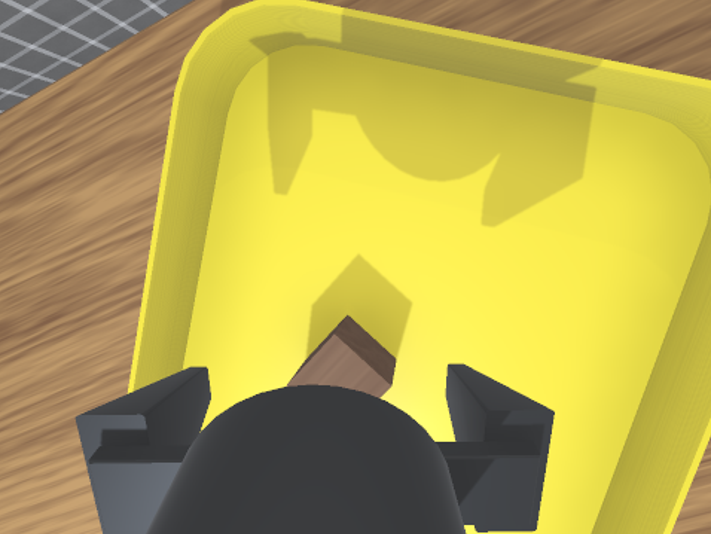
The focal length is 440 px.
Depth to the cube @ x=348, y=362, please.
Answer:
Looks like 19.5 centimetres.
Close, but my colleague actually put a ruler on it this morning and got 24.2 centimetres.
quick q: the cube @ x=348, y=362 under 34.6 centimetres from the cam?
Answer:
yes
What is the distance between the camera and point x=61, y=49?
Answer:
84.7 centimetres from the camera.
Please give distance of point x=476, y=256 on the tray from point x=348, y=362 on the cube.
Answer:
It comes to 10 centimetres.
